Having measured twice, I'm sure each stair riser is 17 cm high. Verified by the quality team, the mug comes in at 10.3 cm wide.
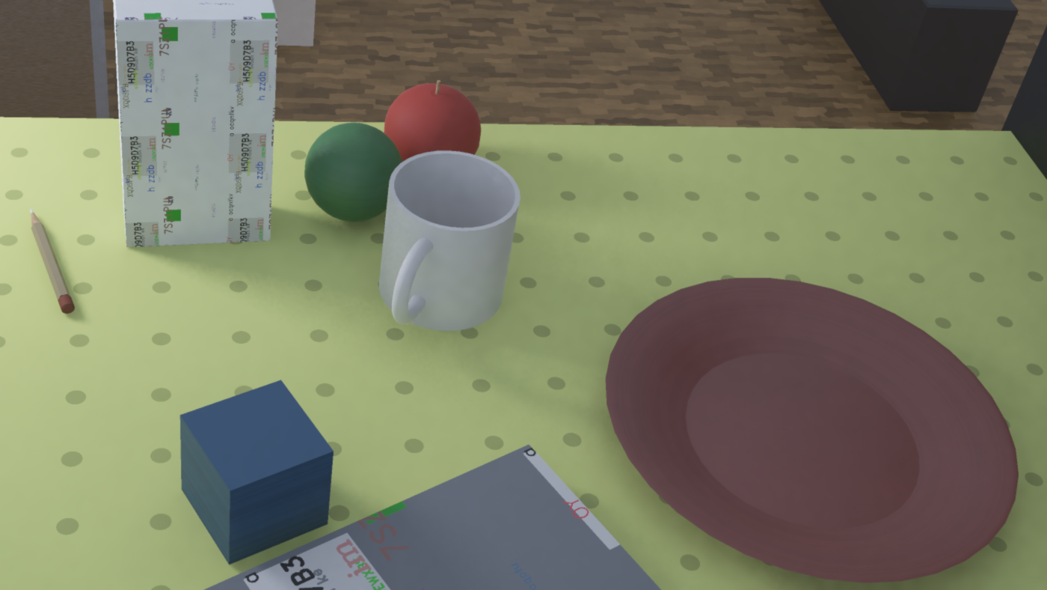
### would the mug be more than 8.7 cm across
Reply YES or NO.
YES

